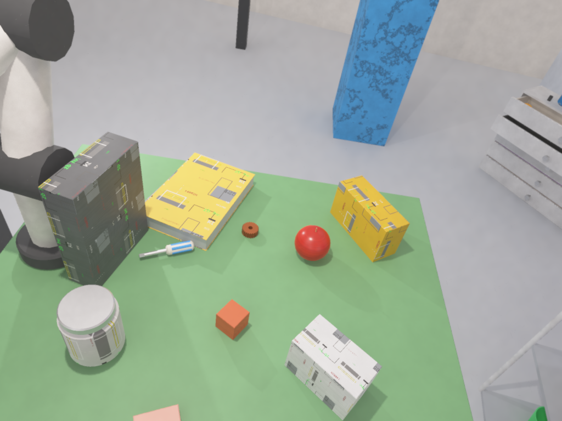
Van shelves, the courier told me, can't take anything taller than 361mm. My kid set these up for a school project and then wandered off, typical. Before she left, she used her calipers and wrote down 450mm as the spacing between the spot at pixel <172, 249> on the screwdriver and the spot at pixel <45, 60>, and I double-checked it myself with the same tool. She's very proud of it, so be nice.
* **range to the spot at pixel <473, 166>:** 2812mm
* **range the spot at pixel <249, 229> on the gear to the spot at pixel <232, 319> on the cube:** 273mm
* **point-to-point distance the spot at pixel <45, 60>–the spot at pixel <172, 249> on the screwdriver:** 450mm
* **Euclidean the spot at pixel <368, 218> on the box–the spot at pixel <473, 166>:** 2127mm
